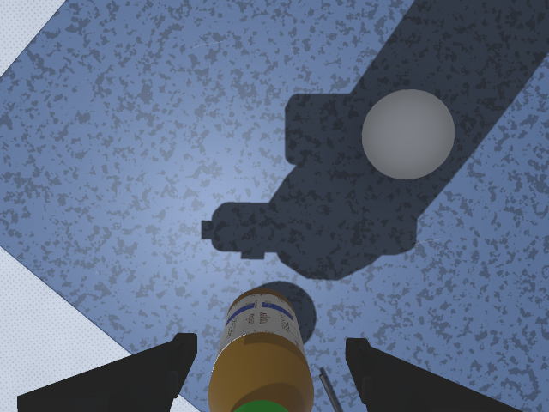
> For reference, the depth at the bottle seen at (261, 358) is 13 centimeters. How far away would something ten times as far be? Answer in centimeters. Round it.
130 centimeters
